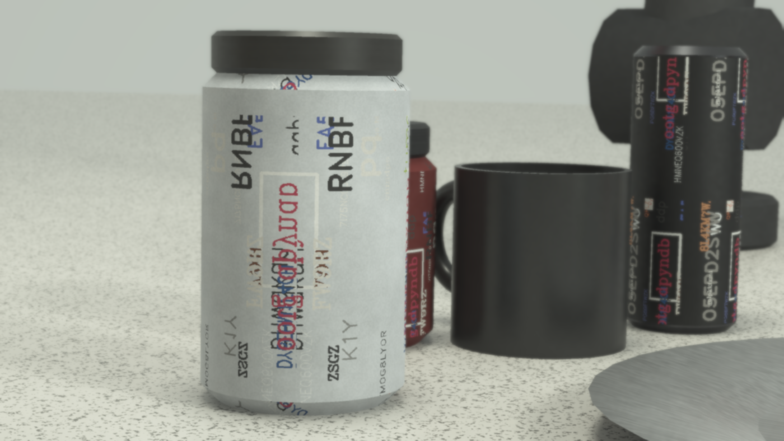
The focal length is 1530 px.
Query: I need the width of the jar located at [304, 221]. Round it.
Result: About 7 cm.
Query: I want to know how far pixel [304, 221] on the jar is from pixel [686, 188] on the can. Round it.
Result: About 25 cm.
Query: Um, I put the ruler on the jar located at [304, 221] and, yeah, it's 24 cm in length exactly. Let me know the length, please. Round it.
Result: 24 cm.
